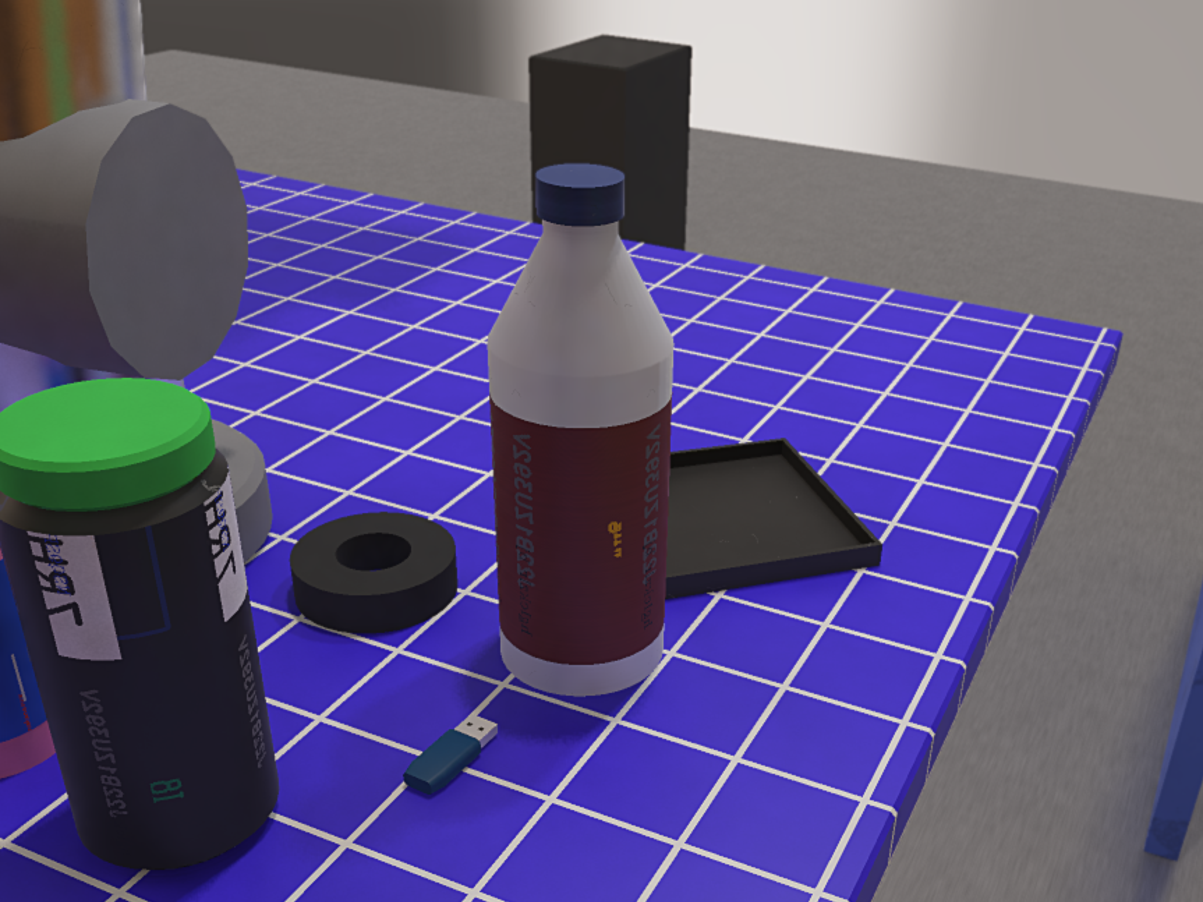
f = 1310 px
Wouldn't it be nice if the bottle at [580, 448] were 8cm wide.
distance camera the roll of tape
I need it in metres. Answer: 0.536
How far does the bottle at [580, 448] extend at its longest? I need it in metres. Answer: 0.199
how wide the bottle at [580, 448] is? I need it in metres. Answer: 0.064
